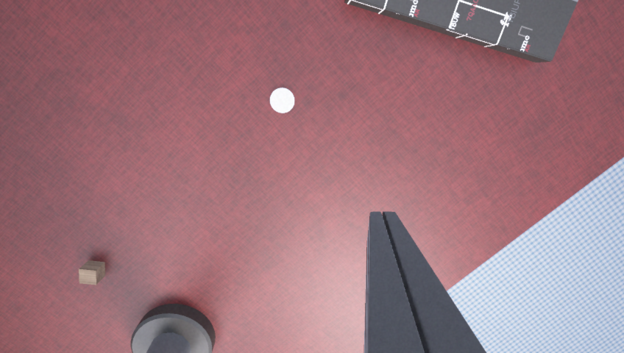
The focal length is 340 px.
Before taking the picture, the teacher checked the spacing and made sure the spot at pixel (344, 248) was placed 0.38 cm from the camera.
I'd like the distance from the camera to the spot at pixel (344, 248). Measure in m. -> I think there's been a mix-up: it looks like 0.378 m, not 0.38 cm.
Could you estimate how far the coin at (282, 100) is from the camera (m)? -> 0.329 m
